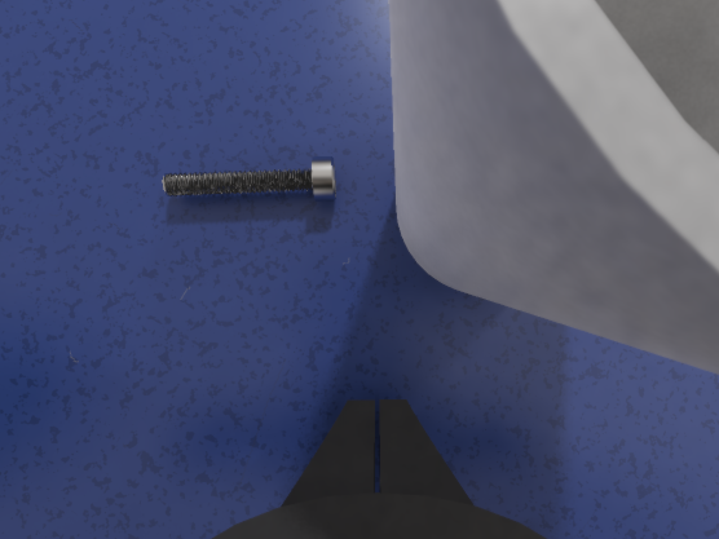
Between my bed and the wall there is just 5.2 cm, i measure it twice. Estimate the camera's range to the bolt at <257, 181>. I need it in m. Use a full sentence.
In camera coordinates, the bolt at <257, 181> has a depth of 0.11 m.
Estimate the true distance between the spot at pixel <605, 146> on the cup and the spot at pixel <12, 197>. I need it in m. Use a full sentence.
The spot at pixel <605, 146> on the cup and the spot at pixel <12, 197> are 0.144 m apart.
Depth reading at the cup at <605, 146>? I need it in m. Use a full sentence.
The camera is separated from the cup at <605, 146> by 0.014 m.
